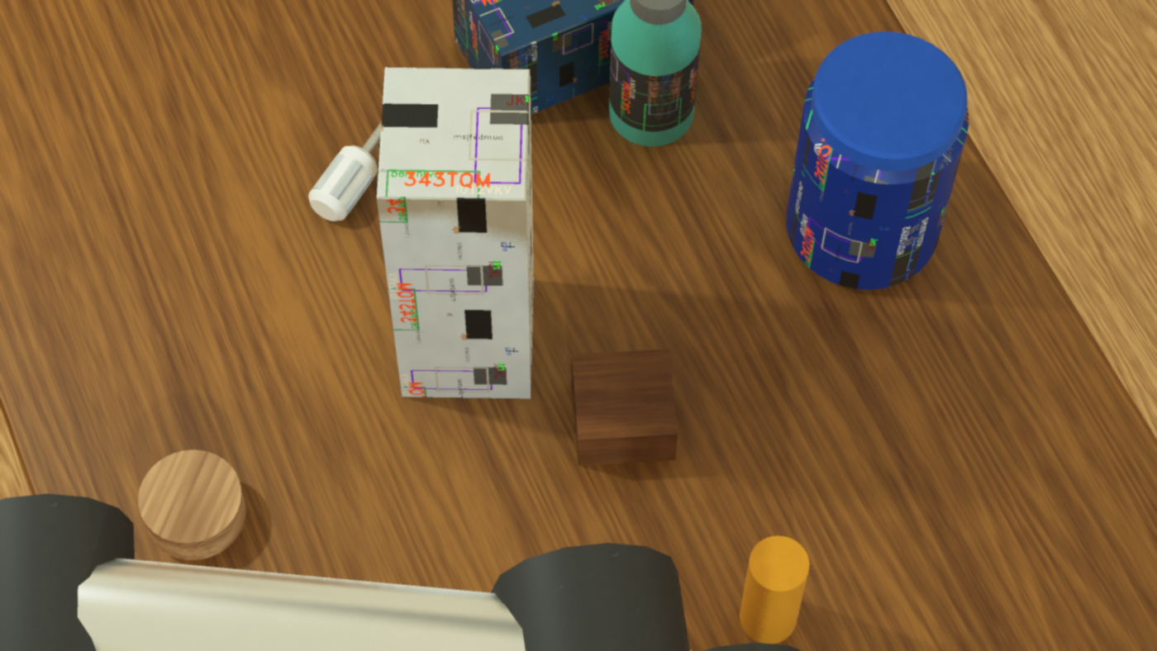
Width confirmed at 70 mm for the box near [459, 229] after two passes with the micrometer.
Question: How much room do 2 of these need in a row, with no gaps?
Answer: 140 mm.

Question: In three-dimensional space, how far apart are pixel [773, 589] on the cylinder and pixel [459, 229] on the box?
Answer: Around 226 mm.

